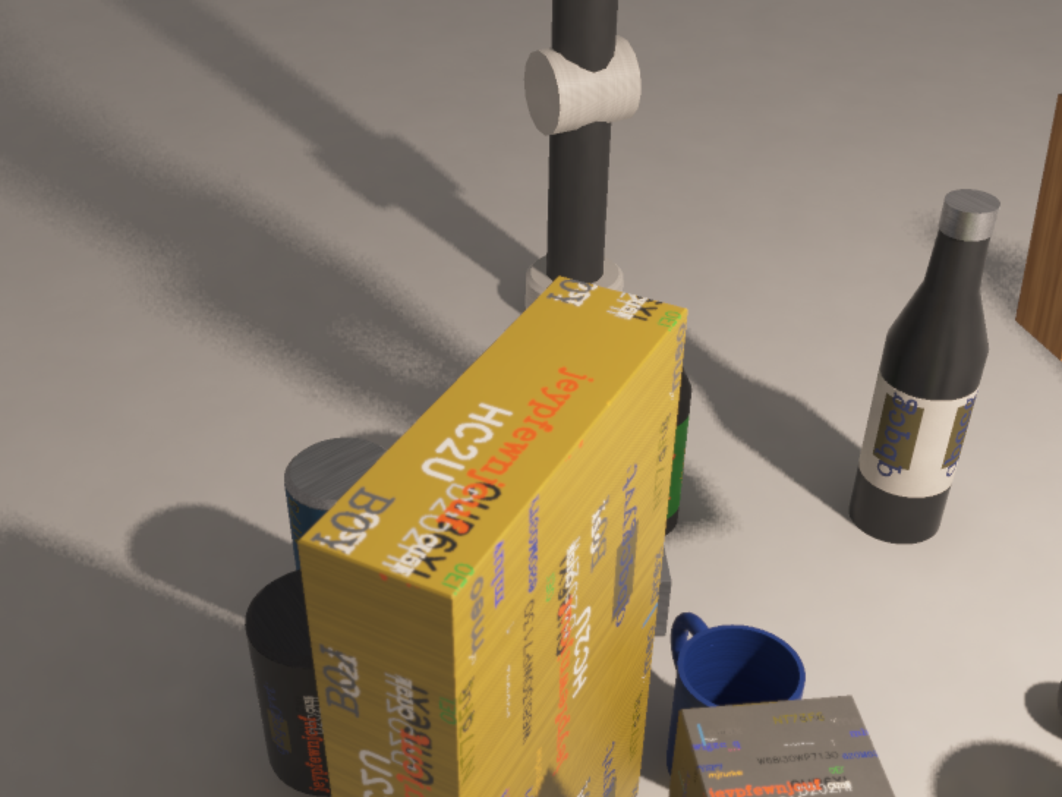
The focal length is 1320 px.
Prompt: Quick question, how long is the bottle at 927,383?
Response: About 23.5 cm.

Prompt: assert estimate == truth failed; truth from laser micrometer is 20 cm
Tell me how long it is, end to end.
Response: 20 cm.

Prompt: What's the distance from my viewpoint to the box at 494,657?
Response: About 38.4 cm.

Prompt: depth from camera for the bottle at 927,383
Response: About 67.6 cm.

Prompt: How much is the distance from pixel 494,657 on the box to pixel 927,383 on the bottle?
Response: About 38.8 cm.

